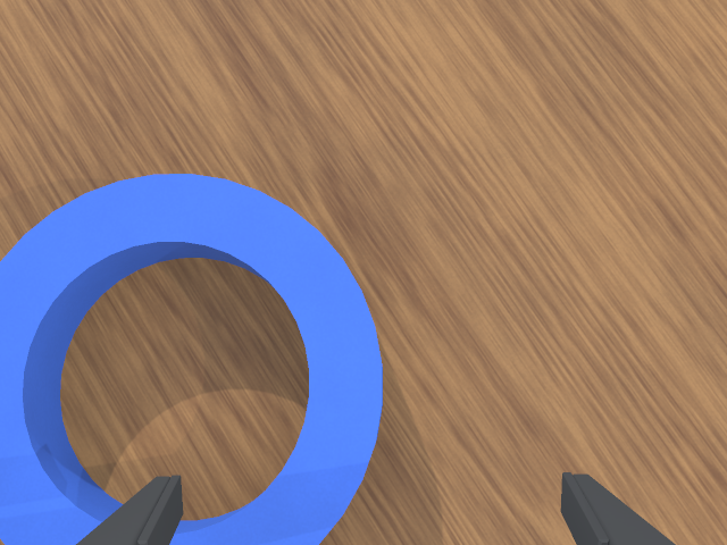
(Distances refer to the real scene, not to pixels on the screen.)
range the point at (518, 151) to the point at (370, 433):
9.6cm
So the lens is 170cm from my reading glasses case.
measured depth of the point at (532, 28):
24.2cm
